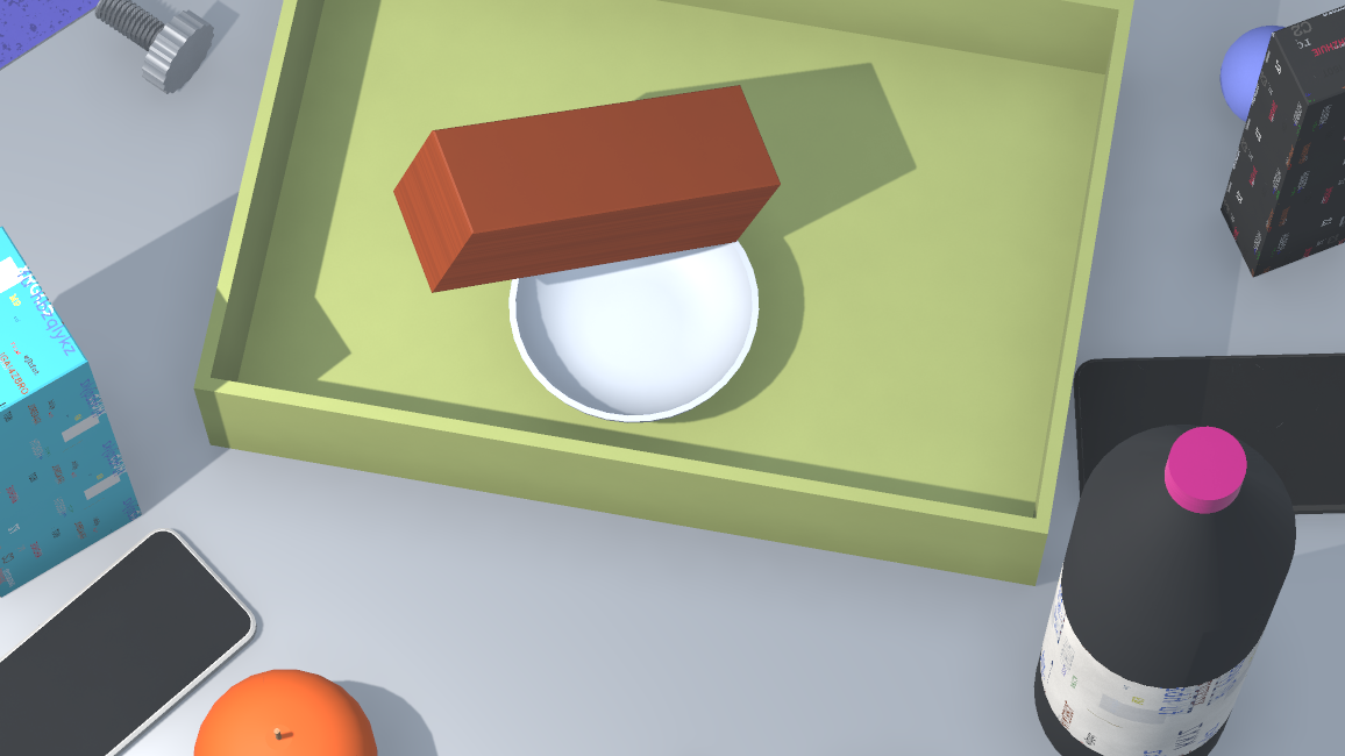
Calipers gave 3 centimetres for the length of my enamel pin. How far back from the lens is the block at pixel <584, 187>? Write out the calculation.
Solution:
Actual span ~ 16.6 cm
Edges: (402, 216), (768, 155)
Span in the image = sqrt((768 - 402)**2 + (216 - 155)**2) = 371 px
Focal length ~ 4550 px
Depth = focal length * actual span / span in the image = 4550 * 16.6 / 371 = 203.6 cm
